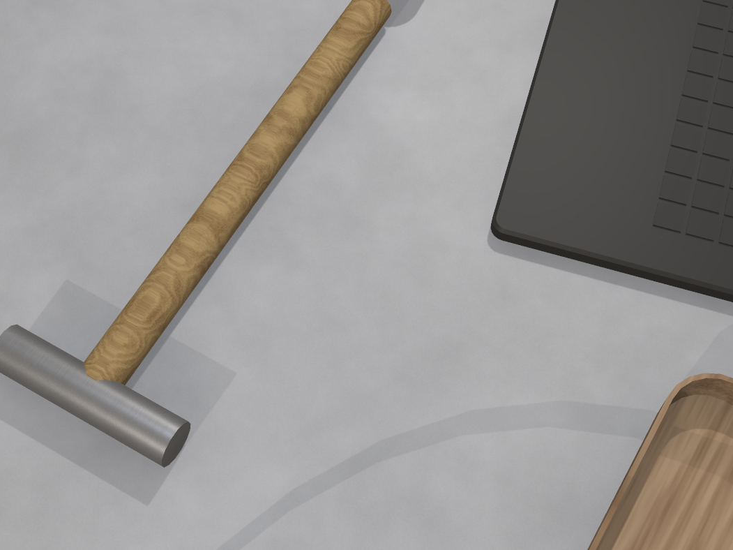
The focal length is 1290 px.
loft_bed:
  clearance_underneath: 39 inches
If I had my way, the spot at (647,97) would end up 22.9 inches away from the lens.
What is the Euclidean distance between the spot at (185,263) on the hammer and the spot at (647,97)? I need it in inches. About 11.7 inches.
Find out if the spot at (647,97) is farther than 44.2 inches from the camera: No
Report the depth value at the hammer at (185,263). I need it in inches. Depth: 27.8 inches.
